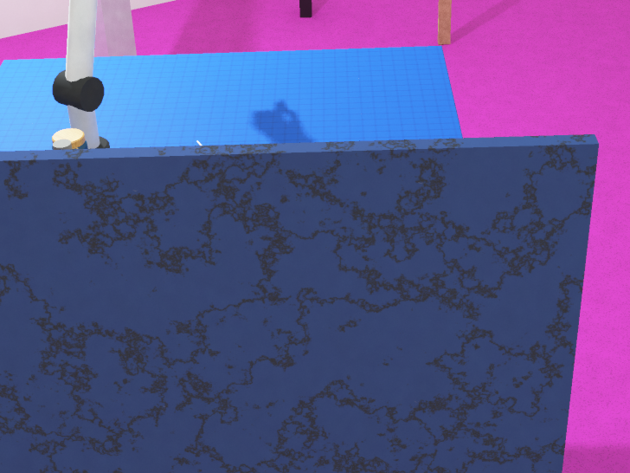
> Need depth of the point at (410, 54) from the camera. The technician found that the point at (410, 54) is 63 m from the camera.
Roughly 2.5 m. The 63 m figure must have the wrong number or unit.
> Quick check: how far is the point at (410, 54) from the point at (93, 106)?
Approx. 0.78 m
